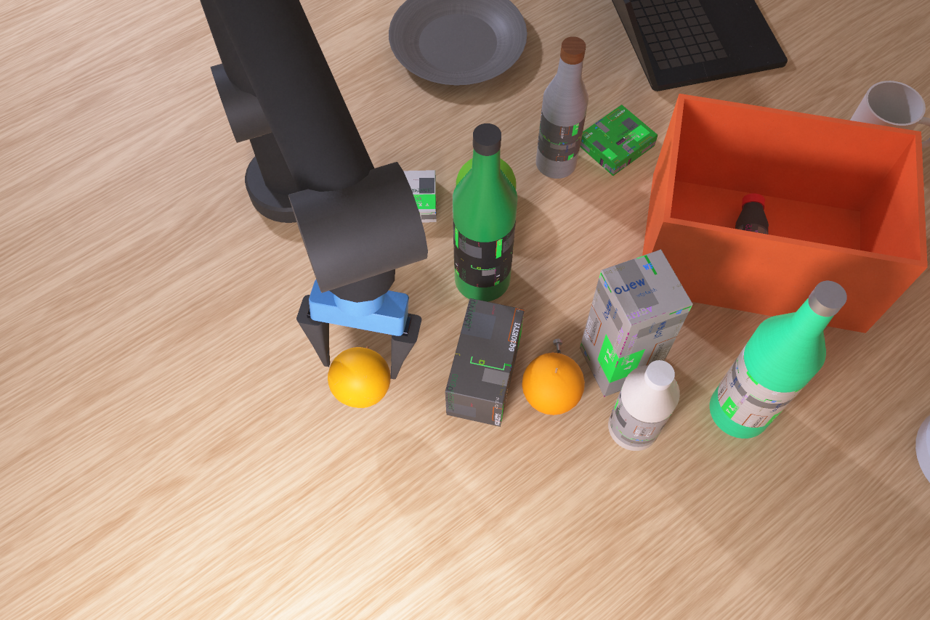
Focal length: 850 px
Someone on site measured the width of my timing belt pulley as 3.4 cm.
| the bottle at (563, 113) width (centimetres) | 5.8 |
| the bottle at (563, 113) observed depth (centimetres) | 111.3 |
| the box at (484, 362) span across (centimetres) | 7.1 |
